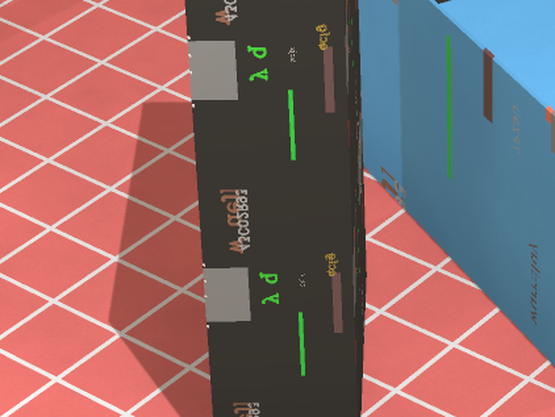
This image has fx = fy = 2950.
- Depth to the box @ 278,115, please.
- 76.7 cm
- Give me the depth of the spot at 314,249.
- 79.1 cm
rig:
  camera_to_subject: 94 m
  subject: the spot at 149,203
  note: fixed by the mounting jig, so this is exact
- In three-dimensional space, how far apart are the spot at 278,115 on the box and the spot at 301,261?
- 4.7 cm
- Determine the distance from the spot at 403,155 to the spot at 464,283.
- 4.8 cm
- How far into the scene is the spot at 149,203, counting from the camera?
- Roughly 94.5 cm. The 94 m figure must have the wrong number or unit.
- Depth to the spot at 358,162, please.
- 84.1 cm
